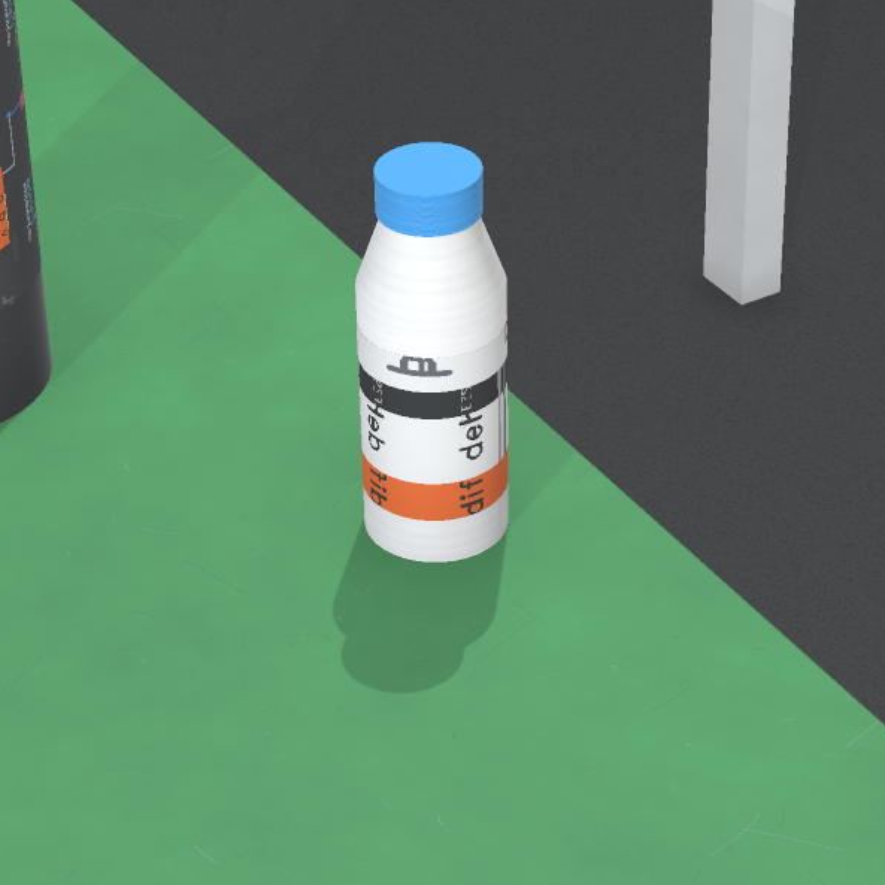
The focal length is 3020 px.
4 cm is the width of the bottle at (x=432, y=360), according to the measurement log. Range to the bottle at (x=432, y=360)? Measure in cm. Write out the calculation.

True size ≈ 4.0 cm (your figure)
Opposite edges: (359, 354), (506, 349)
Size in pixels = √((506 − 359)² + (354 − 349)²) = 147 px
Distance from the camera = focal length × true size / size in pixels = 3020 × 4.0 / 147 = 82.2 cm
